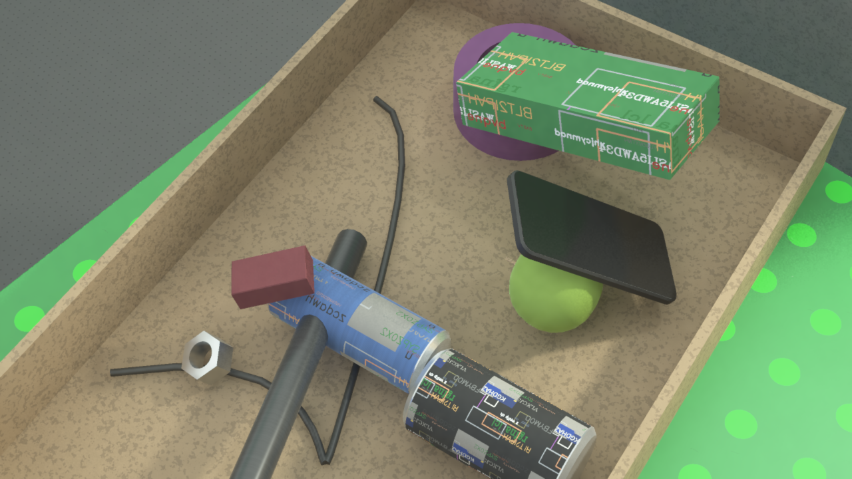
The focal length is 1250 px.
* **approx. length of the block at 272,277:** 2.3 inches.
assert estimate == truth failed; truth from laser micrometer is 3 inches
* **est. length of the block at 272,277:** 3 inches.
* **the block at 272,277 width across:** 1.8 inches.
